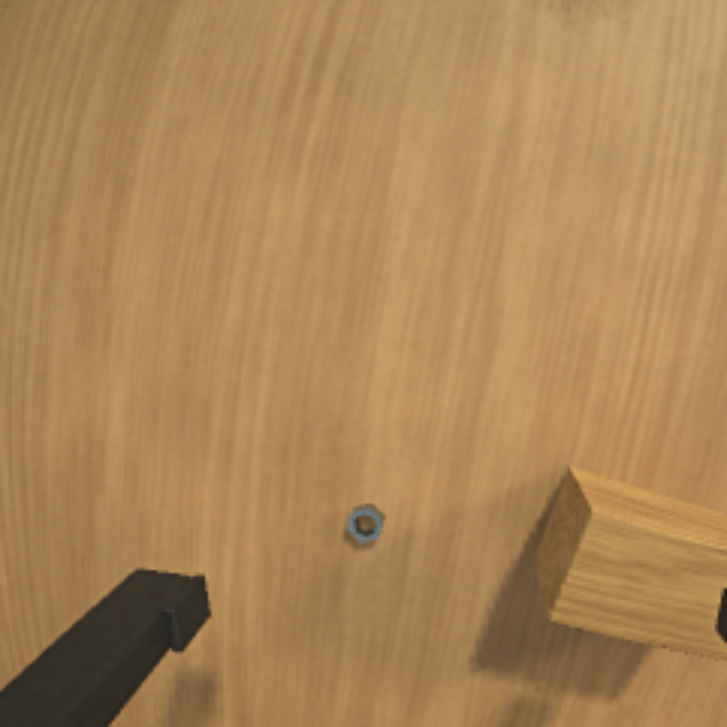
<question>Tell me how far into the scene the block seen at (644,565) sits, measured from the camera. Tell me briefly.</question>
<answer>That's 122 mm.</answer>
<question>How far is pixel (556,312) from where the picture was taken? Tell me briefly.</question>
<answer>The camera is 158 mm from pixel (556,312).</answer>
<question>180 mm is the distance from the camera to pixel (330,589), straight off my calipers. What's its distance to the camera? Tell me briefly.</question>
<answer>The answer is 180 mm.</answer>
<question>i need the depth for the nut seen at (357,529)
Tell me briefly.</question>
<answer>That's 172 mm.</answer>
